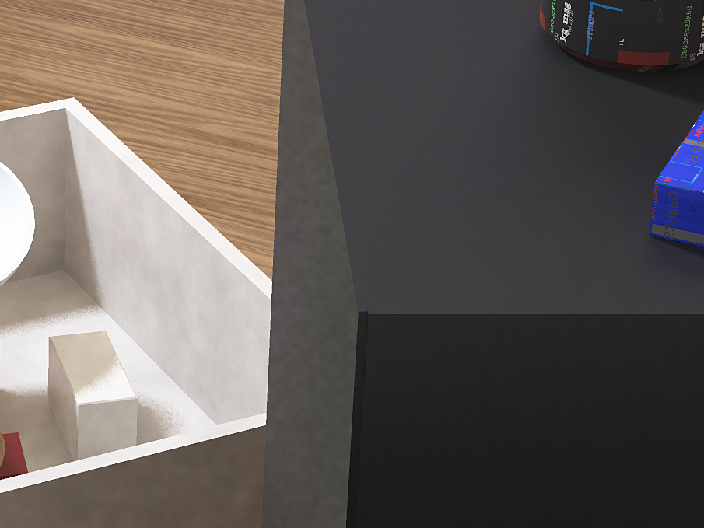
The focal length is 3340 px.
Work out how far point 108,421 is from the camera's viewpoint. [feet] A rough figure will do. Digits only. 6
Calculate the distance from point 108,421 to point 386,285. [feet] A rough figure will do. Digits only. 2
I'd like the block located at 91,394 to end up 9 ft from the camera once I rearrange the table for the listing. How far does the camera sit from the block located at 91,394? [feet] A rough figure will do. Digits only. 6
